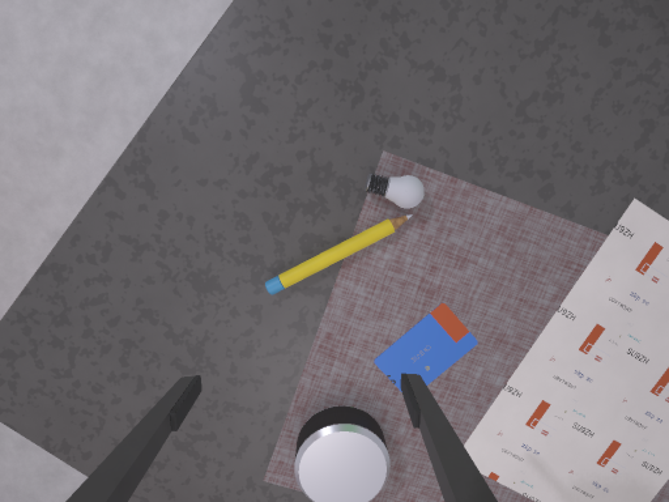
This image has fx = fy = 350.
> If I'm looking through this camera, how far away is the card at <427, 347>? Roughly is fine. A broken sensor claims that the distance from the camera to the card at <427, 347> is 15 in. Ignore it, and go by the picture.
About 13 in
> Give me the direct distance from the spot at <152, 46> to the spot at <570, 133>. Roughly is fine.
About 44 in
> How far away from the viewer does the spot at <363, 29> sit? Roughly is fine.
About 11 in
